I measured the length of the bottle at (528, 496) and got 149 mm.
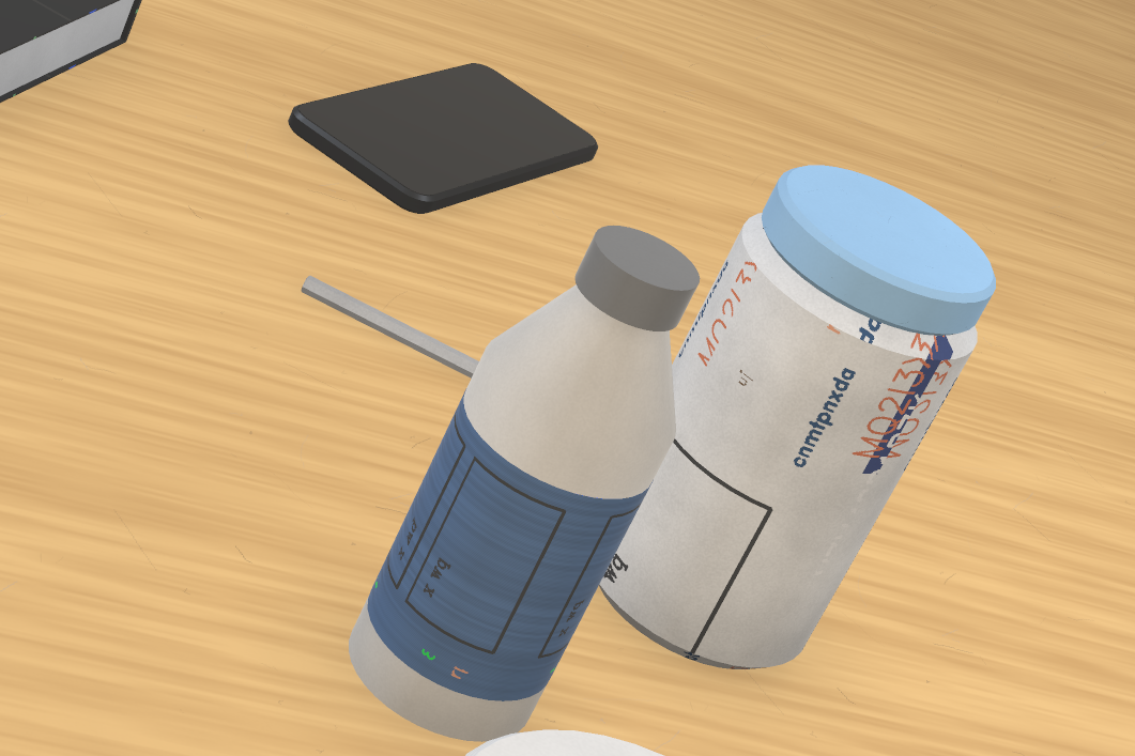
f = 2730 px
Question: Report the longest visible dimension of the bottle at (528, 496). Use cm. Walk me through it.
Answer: Real size = 14.9 cm (as stated)
No estimate is needed, so the answer is 14.9 cm.
